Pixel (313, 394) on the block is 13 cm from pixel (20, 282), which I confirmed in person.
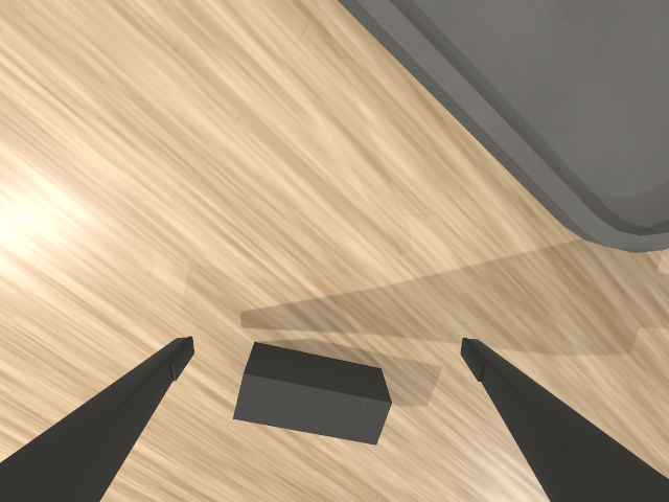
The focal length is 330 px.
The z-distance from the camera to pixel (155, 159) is 12.7 cm.
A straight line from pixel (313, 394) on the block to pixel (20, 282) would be 13 cm long.
